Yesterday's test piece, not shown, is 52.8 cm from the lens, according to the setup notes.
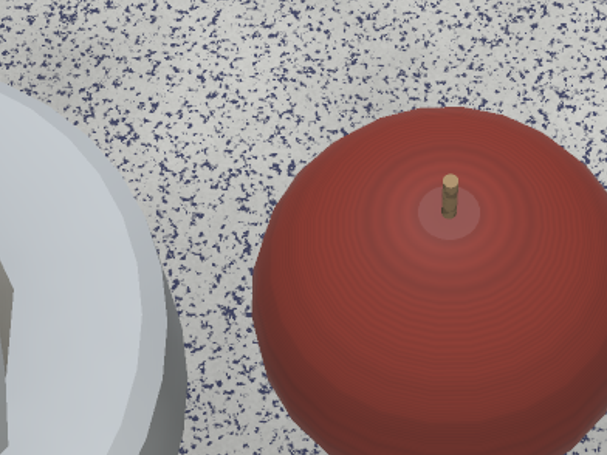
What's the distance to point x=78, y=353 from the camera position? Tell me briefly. 25.5 cm, roughly.
